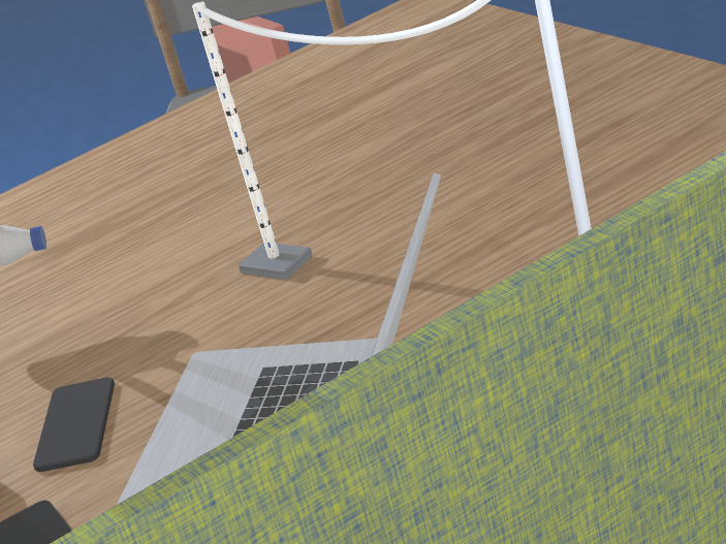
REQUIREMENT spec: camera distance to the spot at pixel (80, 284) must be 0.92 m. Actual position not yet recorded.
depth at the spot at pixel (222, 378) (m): 1.69
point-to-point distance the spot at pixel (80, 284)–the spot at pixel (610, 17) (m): 2.74
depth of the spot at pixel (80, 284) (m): 1.99
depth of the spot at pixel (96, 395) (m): 1.73
